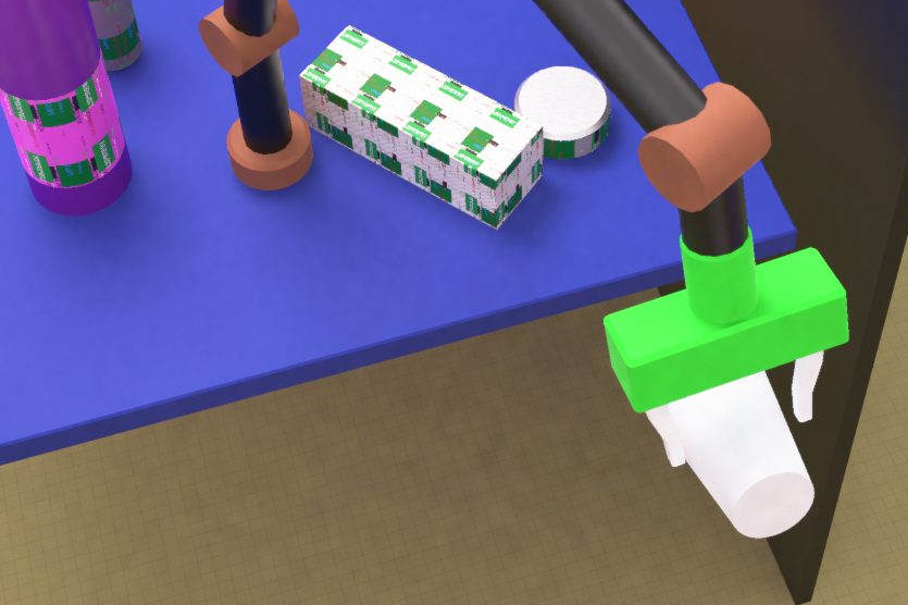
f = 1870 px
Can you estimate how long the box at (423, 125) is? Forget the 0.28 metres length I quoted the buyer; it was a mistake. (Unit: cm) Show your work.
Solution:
Distance ≈ 160.8 cm
Opposite edges: (311, 63), (533, 185)
Apparent span = sqrt((533 - 311)^2 + (185 - 63)^2) = 253 px
Physical span = distance * apparent span / focal length = 160.8 * 253 / 1870 = 21.8 cm
